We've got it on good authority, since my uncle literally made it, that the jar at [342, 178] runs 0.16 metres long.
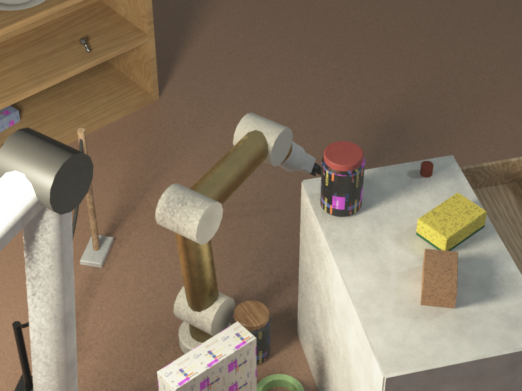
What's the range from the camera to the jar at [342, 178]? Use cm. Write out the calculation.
Physical span = 16.0 cm (from the question)
Endpoints: (340, 216), (344, 141)
Apparent span = sqrt((344 - 340)^2 + (216 - 141)^2) = 75 px
Focal length ≈ 1180 px
Distance = focal length * physical span / apparent span = 1180 * 16.0 / 75 = 251.7 cm
